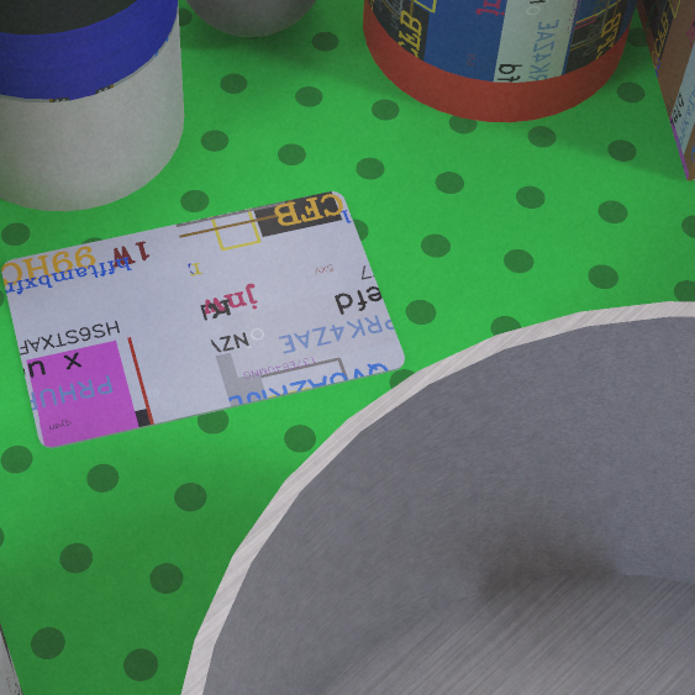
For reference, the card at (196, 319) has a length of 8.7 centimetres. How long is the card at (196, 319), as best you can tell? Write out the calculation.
Real span = 8.7 cm, as given
Answer: 8.7 cm
